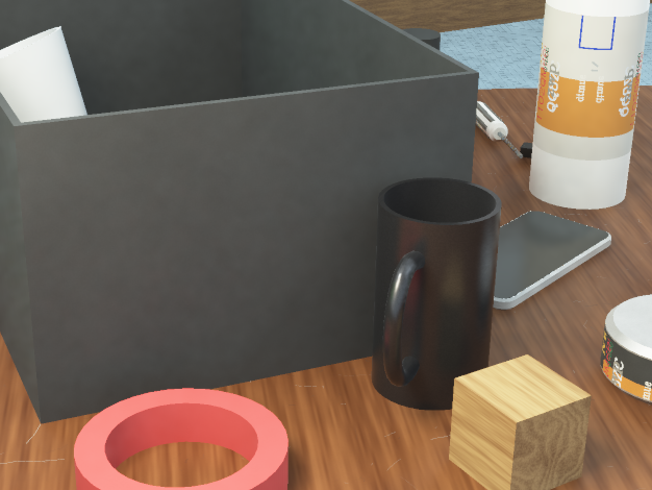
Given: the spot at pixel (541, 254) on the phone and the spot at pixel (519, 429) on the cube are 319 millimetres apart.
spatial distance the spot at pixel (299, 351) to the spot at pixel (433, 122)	170 millimetres
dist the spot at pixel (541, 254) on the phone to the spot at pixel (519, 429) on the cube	319 millimetres
